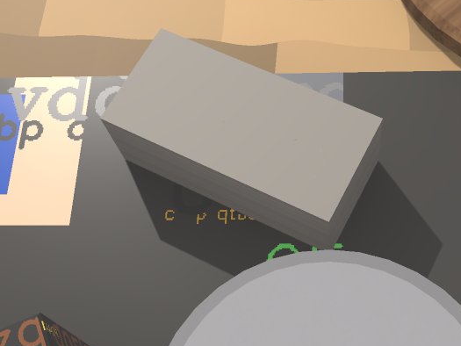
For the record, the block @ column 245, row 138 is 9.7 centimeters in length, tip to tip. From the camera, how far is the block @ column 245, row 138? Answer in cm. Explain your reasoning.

Physical size = 9.7 cm (as stated)
Endpoints: (126, 79), (363, 189)
Size in the image = √((363 − 126)² + (189 − 79)²) = 261 px
Focal length ≈ 740 px
Distance = focal length × physical size ÷ size in the image = 740 × 9.7 ÷ 261 = 27.5 cm
